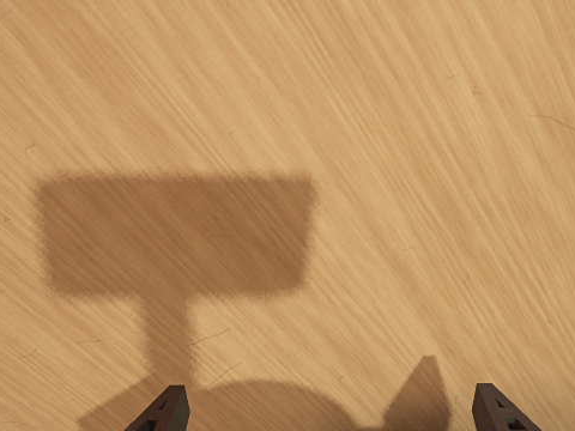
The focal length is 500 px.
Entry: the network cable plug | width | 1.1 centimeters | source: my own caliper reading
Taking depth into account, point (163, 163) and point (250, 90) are 3.3 centimeters apart.
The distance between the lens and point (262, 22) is 12.5 centimeters.
